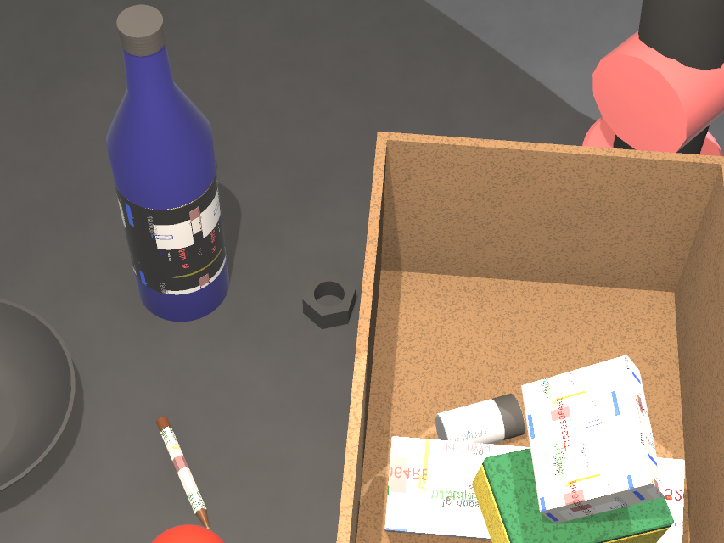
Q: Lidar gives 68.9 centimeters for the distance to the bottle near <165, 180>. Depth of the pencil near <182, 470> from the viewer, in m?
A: 0.736
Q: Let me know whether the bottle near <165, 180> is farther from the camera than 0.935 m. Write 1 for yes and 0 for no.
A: 0
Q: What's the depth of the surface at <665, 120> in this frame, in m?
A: 0.759
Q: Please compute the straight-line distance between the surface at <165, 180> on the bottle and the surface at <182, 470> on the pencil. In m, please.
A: 0.164
